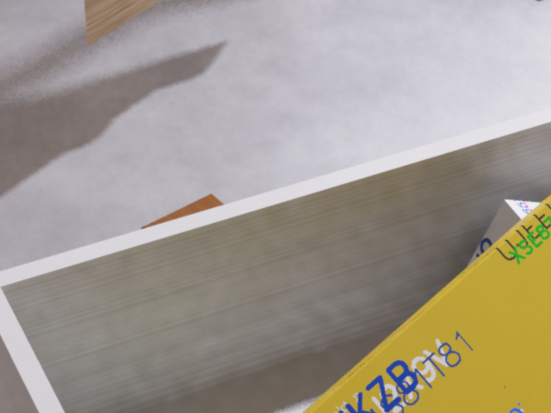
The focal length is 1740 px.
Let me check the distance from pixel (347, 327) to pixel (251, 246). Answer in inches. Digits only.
3.9
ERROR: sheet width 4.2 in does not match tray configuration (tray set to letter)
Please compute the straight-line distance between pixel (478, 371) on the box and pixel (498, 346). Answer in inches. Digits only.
0.6
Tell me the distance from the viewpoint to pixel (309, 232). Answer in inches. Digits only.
34.9
